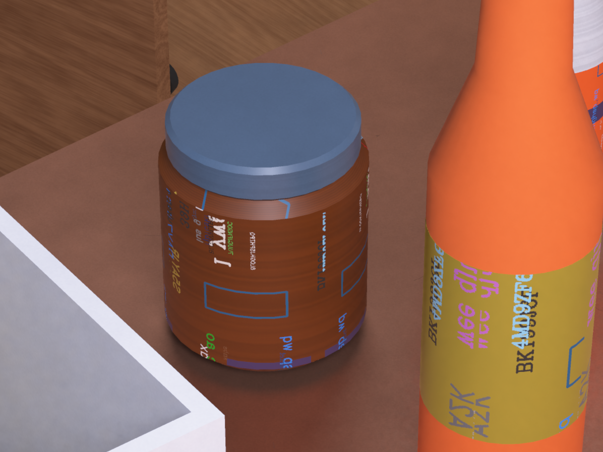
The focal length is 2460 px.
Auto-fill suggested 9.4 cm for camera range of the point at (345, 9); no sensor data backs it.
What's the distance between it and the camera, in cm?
It's roughly 287 cm from the lens.
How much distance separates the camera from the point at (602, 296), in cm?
I'd say 99 cm.
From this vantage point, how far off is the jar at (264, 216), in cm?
I'd estimate 90.2 cm.
